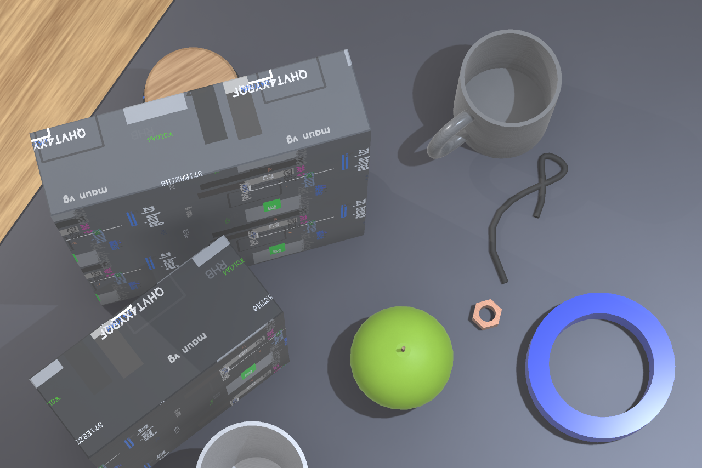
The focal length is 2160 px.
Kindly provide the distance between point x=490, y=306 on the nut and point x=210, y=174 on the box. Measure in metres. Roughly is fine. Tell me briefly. Around 0.3 m.
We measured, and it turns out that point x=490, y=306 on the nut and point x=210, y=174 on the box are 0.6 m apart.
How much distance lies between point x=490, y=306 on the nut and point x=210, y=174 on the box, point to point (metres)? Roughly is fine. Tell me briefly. Based on your figure, 0.6 m.
